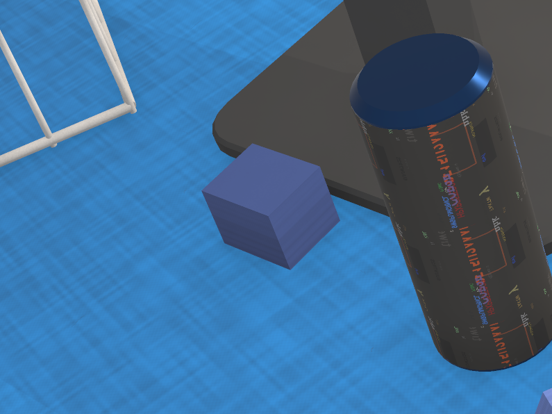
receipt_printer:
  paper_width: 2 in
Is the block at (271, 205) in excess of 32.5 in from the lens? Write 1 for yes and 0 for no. 0
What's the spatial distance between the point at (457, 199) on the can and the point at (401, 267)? Roughly 5 in
